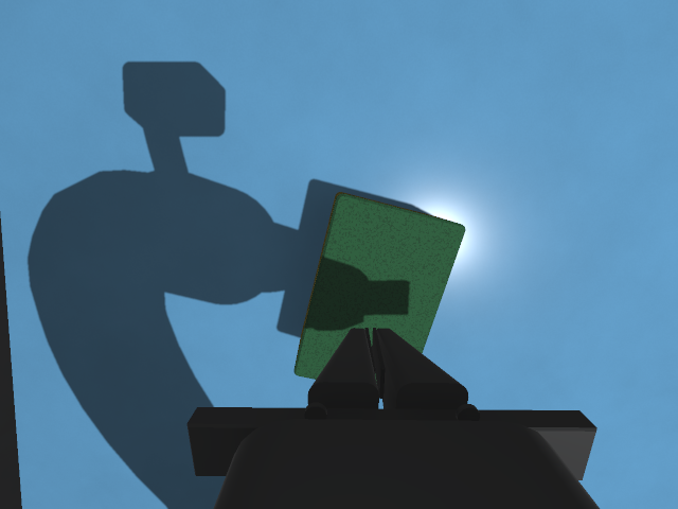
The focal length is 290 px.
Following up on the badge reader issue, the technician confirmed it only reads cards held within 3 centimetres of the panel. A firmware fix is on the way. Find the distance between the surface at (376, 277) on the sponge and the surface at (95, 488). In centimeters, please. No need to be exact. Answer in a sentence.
Going straight from the surface at (376, 277) on the sponge to the surface at (95, 488) covers 24 centimetres.
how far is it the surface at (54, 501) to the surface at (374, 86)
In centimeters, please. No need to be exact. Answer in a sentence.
A straight line from the surface at (54, 501) to the surface at (374, 86) would be 33 centimetres long.
